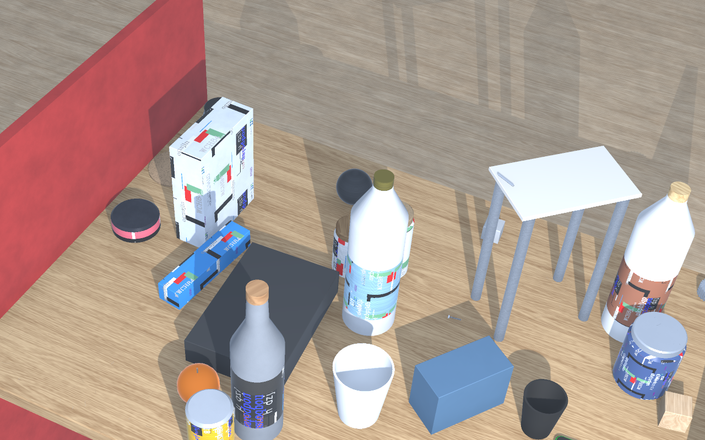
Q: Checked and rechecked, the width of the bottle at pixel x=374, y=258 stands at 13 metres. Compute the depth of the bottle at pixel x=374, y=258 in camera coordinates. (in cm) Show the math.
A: 13 metres can't be right, so I'll go by the picture.
Actual span ≈ 8.5 cm
Edges: (348, 250), (403, 254)
Span in pixels = √((403 − 348)² + (254 − 250)²) = 55 px
Focal length ≈ 1000 px
Depth = focal length × actual span / span in pixels = 1000 × 8.5 / 55 = 154.5 cm
